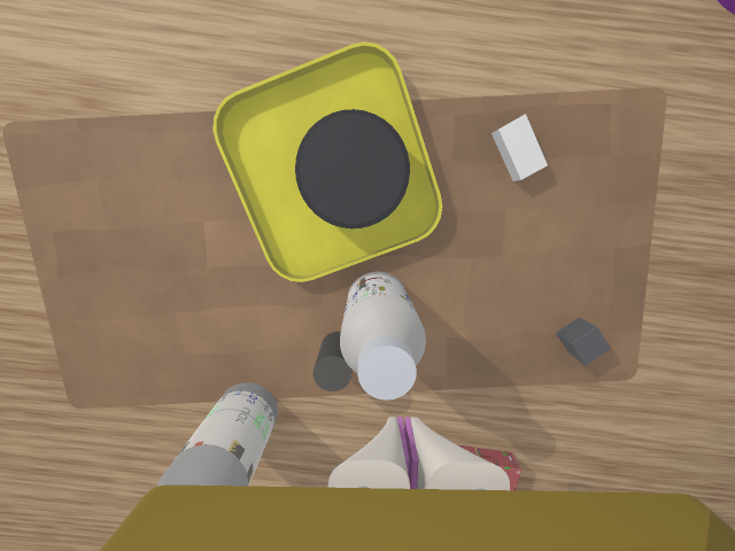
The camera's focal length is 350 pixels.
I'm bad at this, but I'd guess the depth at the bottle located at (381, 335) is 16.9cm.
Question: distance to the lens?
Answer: 19cm

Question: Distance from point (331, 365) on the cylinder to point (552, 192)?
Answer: 23.4cm

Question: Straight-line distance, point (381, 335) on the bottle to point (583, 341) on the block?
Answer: 20.5cm

